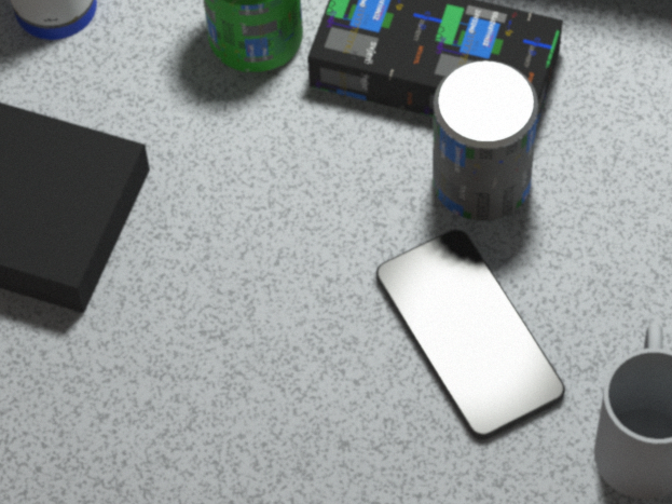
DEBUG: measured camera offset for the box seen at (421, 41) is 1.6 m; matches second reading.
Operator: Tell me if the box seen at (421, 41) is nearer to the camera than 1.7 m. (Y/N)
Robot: Y
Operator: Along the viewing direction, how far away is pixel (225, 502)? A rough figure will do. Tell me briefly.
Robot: The camera is 1.5 m from pixel (225, 502).
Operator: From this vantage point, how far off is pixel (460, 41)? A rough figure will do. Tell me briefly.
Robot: 1.6 m.
